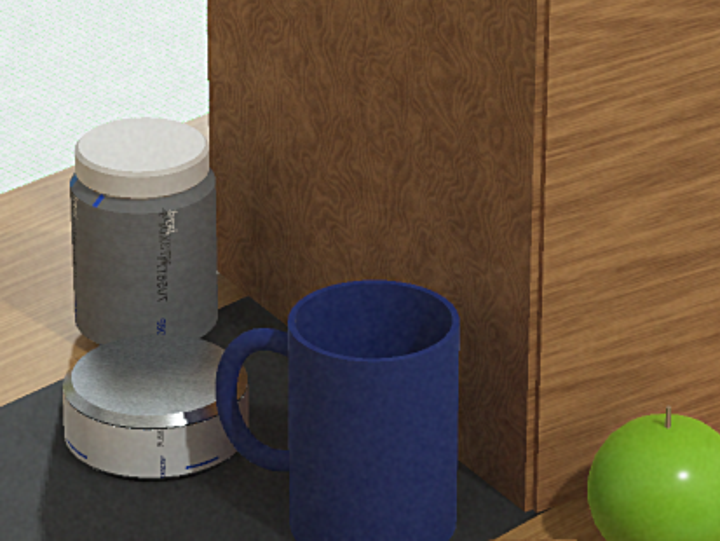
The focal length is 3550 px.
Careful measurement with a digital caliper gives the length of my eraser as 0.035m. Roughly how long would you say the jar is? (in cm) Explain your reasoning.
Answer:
Distance: about 172.8 cm
Opposite edges: (141, 117), (145, 334)
Apparent size = sqrt((145 - 141)^2 + (334 - 117)^2) = 217 px
True size = distance * apparent size / focal length = 172.8 * 217 / 3550 = 10.6 cm
